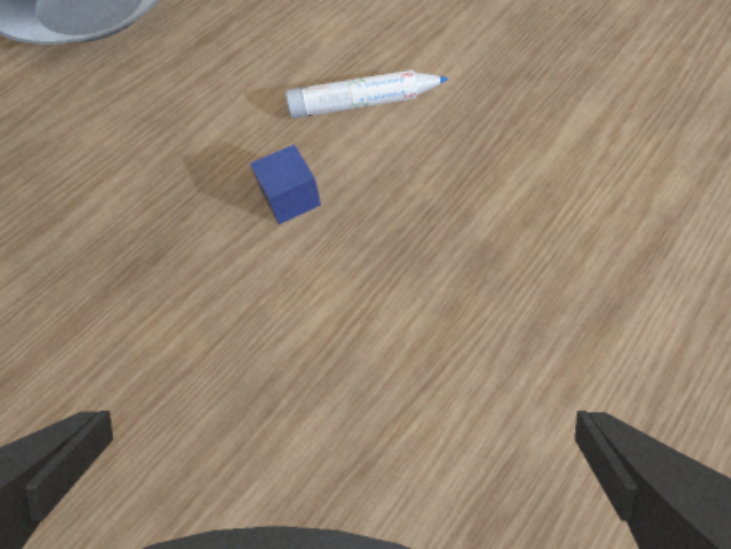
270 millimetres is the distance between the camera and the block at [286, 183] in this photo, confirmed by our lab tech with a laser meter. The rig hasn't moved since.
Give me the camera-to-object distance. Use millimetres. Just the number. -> 270
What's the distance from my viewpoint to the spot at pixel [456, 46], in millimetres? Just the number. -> 342
